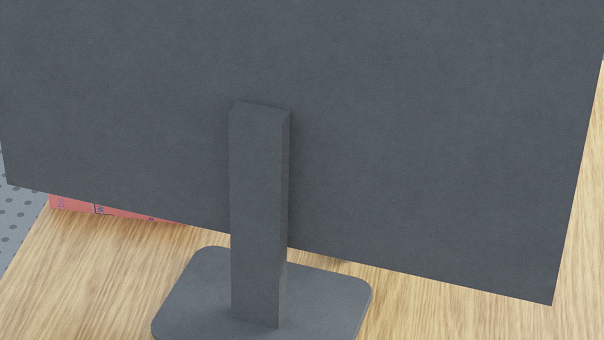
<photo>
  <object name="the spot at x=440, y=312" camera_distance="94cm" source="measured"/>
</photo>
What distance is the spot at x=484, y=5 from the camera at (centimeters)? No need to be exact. Approximately 72cm.
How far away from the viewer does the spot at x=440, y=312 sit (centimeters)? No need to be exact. 94cm.
